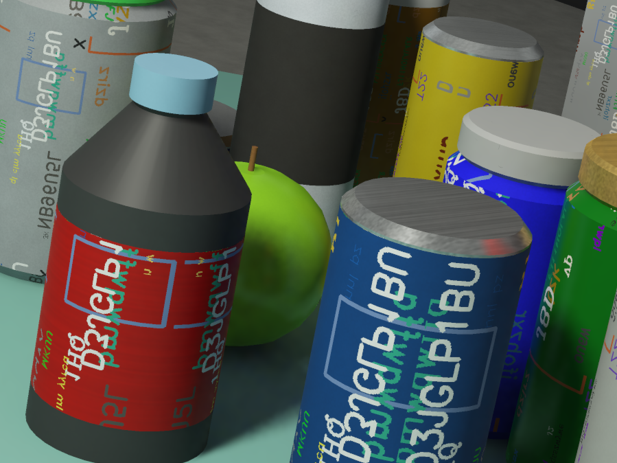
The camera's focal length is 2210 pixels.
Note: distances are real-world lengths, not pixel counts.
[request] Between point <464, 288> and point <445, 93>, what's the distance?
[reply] 0.223 m.
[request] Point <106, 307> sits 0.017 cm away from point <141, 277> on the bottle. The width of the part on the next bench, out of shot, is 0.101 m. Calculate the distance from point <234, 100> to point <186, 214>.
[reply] 0.502 m.
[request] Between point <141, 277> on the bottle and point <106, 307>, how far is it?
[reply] Roughly 0.017 m. The 0.017 cm figure must have the wrong number or unit.
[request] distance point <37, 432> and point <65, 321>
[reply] 0.048 m.
